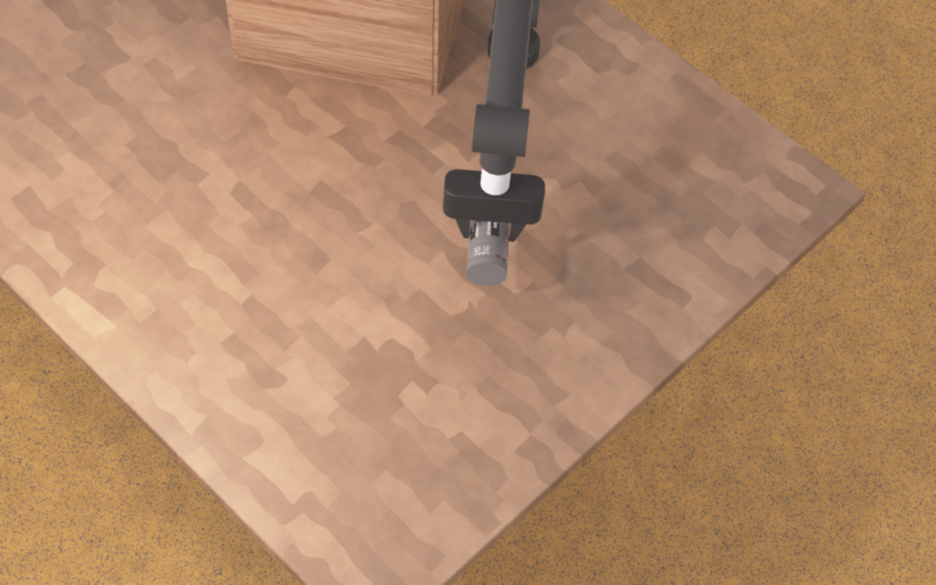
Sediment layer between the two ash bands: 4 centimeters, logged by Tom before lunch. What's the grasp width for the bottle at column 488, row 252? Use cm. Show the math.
Distance from the camera ≈ 250.5 cm
Opposite edges: (468, 252), (508, 254)
Size in pixels = √((508 - 468)² + (254 - 252)²) = 40 px
Focal length ≈ 1620 px
True size = distance from the camera · size in pixels / focal length = 250.5 · 40 / 1620 = 6.2 cm
